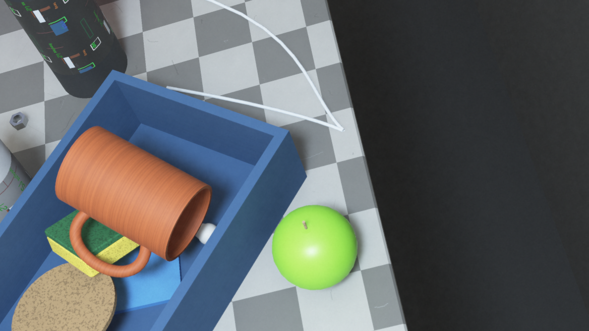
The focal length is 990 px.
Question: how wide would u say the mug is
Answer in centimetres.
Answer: In reality, the mug is 12.6 centimetres wide.

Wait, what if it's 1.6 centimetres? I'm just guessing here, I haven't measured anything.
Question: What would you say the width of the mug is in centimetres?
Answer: The width across the mug works out to 12.6 centimetres.

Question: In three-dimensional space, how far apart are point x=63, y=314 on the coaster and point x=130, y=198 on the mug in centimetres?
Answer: The straight-line distance between point x=63, y=314 on the coaster and point x=130, y=198 on the mug is 12.6 centimetres.

